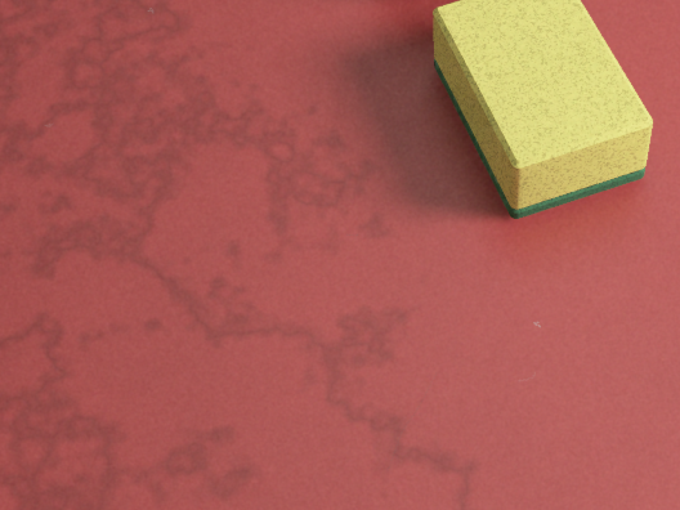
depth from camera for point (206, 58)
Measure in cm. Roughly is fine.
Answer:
70
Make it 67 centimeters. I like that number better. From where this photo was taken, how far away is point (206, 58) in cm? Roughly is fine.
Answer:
70
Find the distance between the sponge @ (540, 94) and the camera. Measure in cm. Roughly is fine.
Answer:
62
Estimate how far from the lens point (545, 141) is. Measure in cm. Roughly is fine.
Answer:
61
